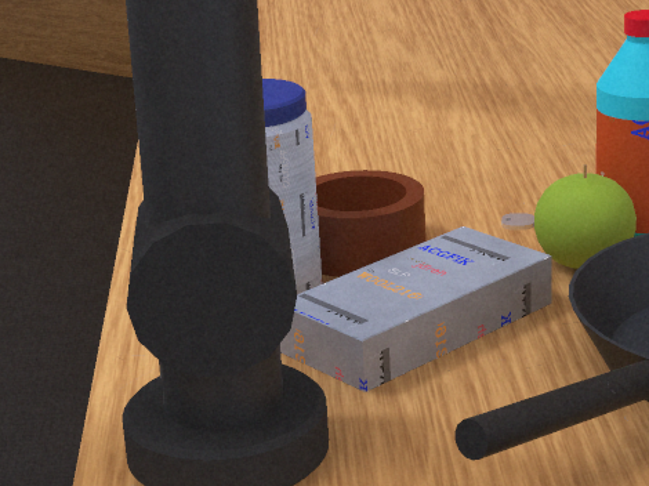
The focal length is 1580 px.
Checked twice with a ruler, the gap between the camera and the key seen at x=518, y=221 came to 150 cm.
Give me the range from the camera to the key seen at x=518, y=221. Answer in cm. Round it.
150
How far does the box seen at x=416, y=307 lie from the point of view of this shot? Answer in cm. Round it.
124
